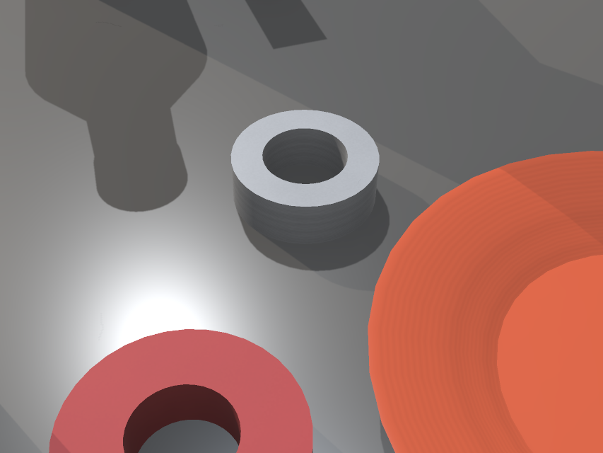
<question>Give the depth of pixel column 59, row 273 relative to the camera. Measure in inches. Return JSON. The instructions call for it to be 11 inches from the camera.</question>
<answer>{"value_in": 11.2}</answer>
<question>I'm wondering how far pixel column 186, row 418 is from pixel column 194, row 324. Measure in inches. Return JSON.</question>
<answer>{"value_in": 1.4}</answer>
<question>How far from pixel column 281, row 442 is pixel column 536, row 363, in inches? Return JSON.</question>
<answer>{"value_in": 3.5}</answer>
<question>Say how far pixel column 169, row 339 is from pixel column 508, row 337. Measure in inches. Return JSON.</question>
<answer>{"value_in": 4.3}</answer>
